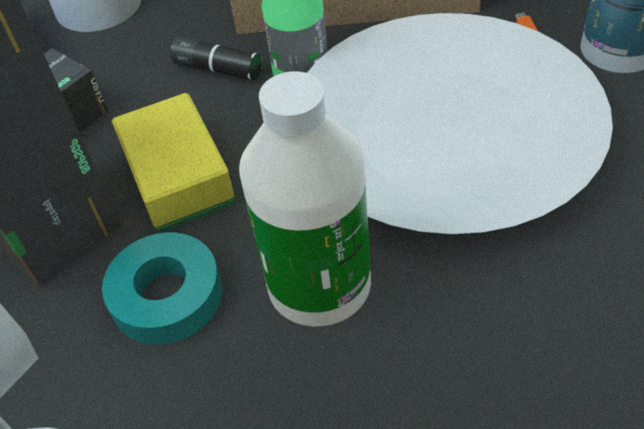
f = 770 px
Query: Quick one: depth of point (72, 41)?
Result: 65 centimetres
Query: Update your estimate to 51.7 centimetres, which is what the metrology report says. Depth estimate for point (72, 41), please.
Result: 51.7 centimetres
